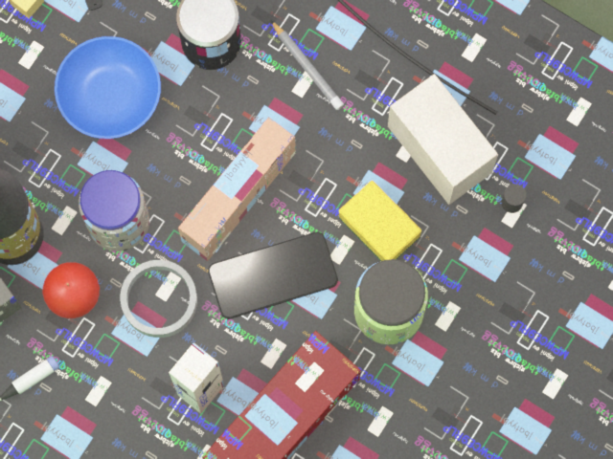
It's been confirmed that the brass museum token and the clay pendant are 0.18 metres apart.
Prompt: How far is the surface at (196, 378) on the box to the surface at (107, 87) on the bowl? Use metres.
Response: They're about 0.44 metres apart.

